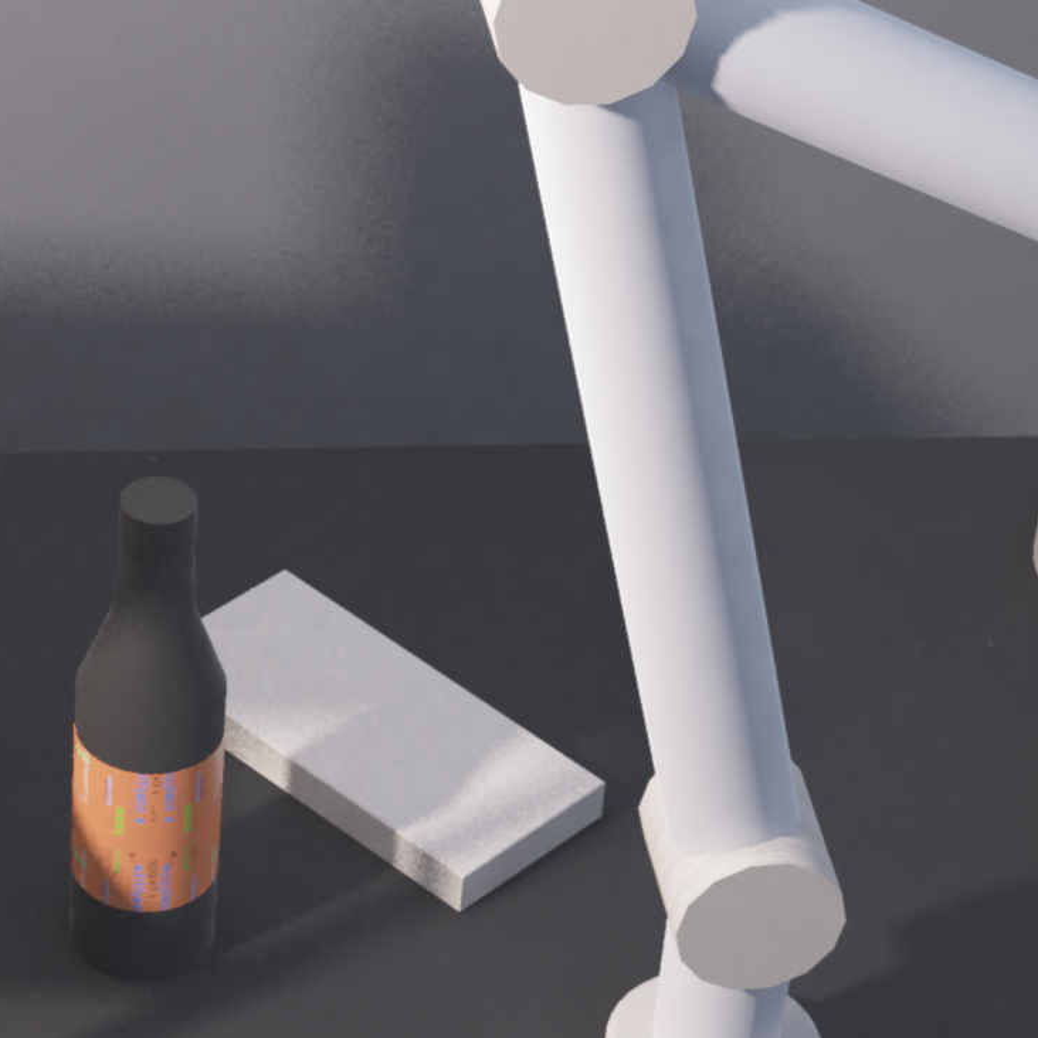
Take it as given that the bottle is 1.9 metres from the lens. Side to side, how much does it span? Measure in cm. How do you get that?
Distance from the camera = 190.0 cm (your figure)
Opposite edges: (76, 727), (224, 731)
Apparent size = √((224 - 76)² + (731 - 727)²) = 148 px
Focal length ≈ 4680 px
Real size = distance from the camera × apparent size / focal length = 190.0 × 148 / 4680 = 6.0 cm
